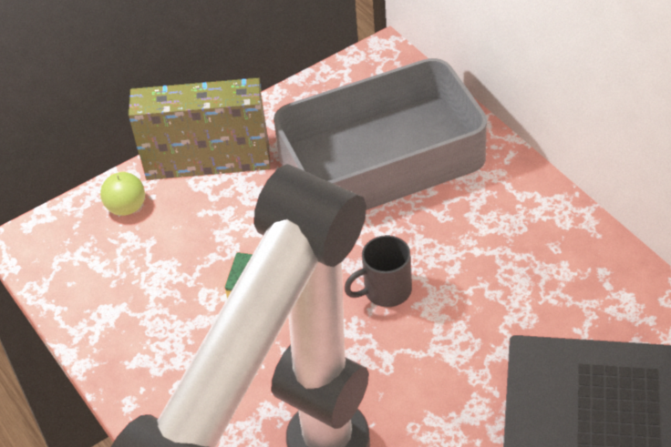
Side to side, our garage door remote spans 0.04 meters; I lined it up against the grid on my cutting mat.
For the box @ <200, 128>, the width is 0.21 meters.
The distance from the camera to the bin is 2.17 meters.
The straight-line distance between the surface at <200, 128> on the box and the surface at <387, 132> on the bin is 0.32 meters.
